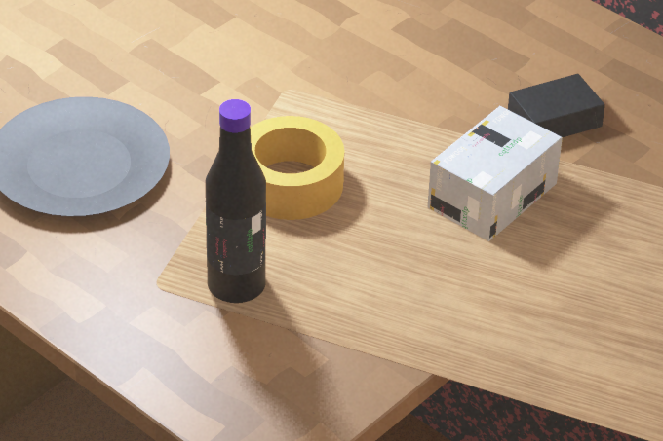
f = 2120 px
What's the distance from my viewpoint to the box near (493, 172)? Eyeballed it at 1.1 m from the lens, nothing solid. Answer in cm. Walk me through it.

Actual span ~ 14.2 cm
Edges: (443, 216), (544, 129)
Apparent span = sqrt((544 - 443)**2 + (216 - 129)**2) = 133 px
Depth = focal length * actual span / apparent span = 2120 * 14.2 / 133 = 226.3 cm
